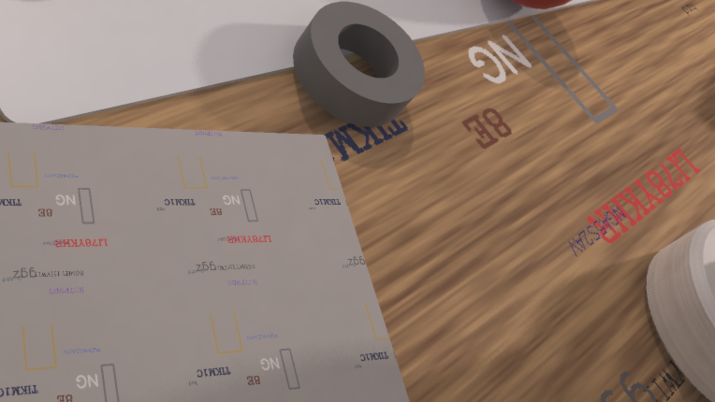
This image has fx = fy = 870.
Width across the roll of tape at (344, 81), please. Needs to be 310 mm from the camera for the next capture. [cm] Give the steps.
Depth ≈ 39.5 cm
Edge pixels: (308, 23), (406, 105)
Span in pixels = √((406 − 308)² + (105 − 23)²) = 128 px
Physical span = depth × span in pixels ÷ focal length = 39.5 × 128 ÷ 870 = 5.8 cm
